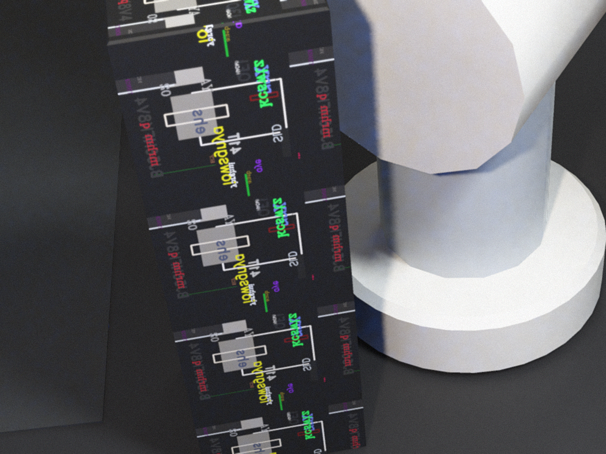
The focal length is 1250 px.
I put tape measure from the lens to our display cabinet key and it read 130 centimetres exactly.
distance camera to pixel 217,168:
41 centimetres
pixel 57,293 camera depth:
60.3 centimetres
